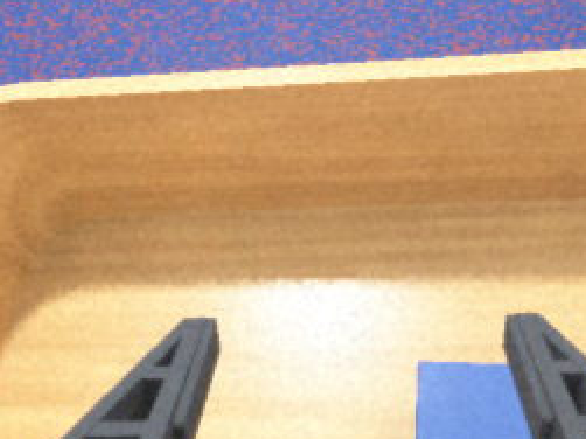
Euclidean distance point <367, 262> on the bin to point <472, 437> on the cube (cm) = 7.1
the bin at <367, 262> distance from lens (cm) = 20.3
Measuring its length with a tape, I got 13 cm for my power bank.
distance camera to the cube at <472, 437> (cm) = 14.3
